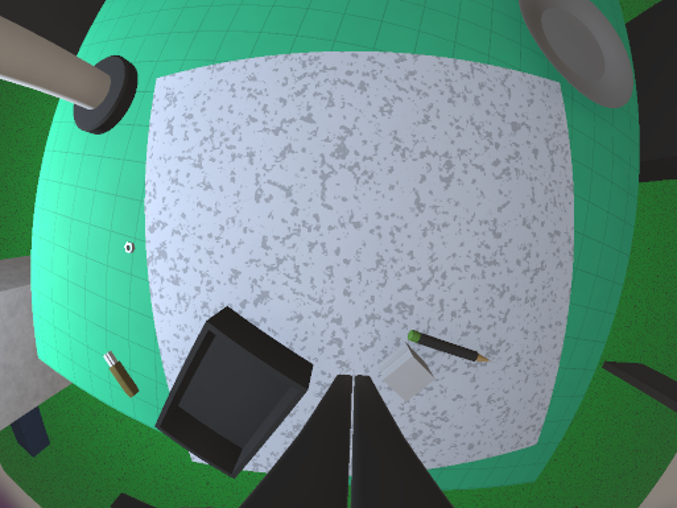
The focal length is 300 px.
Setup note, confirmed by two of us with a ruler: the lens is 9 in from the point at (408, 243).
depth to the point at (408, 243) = 9 in.
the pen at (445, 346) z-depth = 9 in.
